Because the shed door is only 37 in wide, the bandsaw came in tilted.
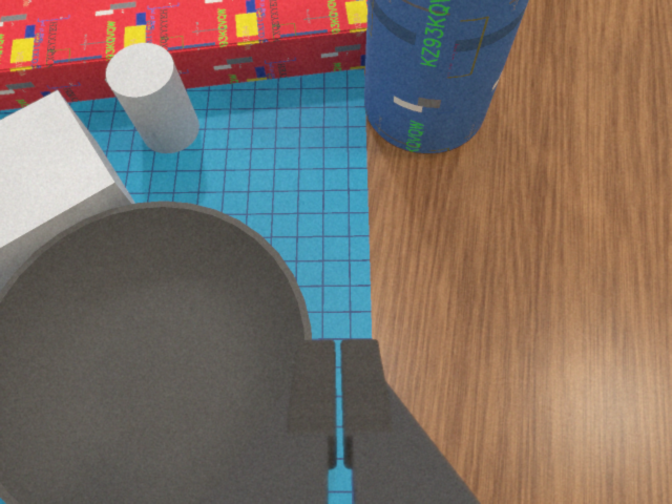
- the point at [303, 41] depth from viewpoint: 11.4 in
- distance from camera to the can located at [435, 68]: 9 in
